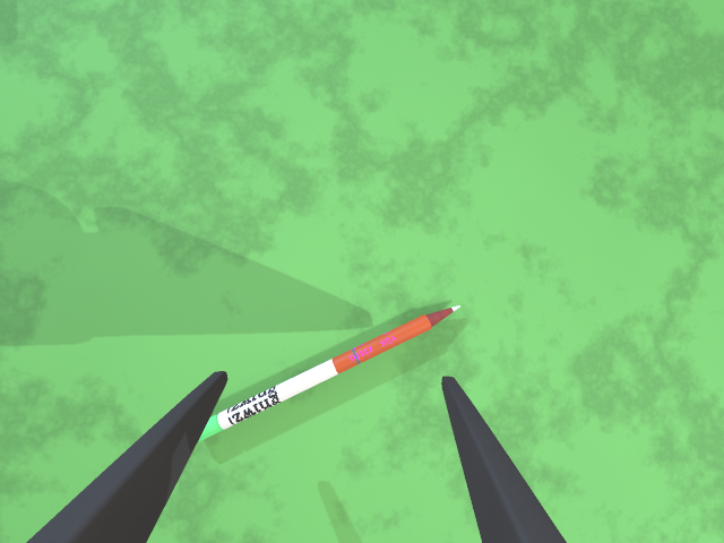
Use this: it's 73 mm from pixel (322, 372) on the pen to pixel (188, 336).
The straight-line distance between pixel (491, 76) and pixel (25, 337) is 287 mm.
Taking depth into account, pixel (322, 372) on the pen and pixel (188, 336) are 73 mm apart.
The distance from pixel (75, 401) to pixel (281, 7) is 237 mm.
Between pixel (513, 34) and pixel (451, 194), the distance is 103 mm.
